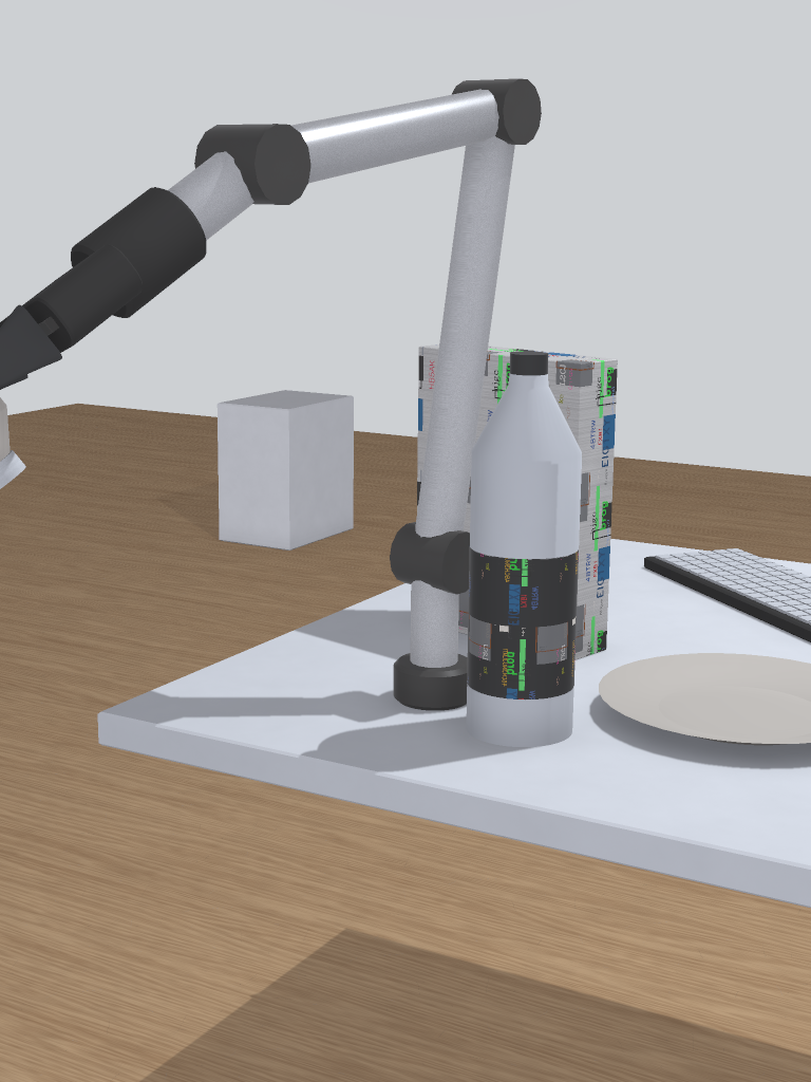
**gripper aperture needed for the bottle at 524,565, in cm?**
I'd put it at 9 cm.

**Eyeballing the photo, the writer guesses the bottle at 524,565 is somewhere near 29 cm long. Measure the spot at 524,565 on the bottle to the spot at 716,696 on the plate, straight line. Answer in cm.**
Approximately 26 cm.

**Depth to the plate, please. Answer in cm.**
Around 141 cm.

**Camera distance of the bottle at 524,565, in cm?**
Somewhere near 126 cm.

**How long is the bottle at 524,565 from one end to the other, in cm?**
close to 31 cm

